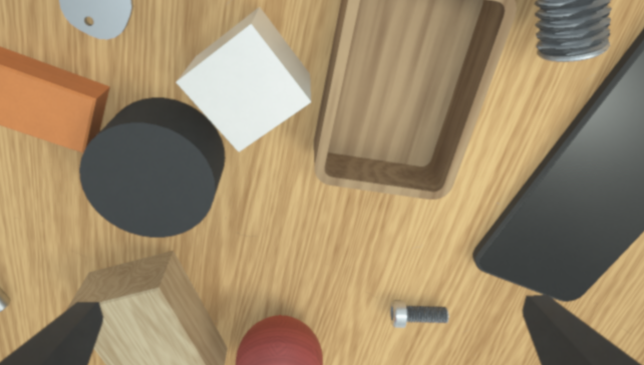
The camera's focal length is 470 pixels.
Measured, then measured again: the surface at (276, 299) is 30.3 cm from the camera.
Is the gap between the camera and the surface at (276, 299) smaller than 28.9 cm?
No
